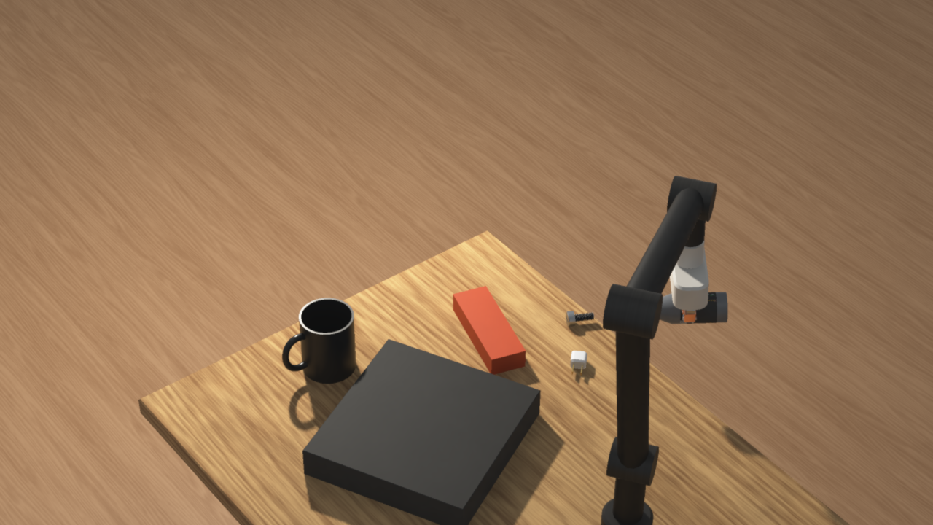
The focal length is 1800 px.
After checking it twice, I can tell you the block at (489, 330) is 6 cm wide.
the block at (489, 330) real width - 6 cm
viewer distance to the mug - 248 cm
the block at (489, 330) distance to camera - 258 cm
